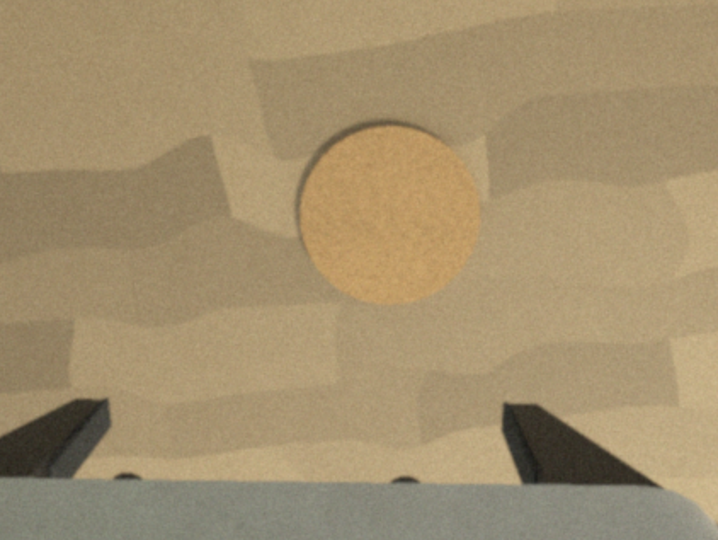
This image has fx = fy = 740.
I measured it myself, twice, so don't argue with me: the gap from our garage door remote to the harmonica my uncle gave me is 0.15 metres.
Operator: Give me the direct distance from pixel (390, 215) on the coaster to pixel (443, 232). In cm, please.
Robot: 2.9 centimetres
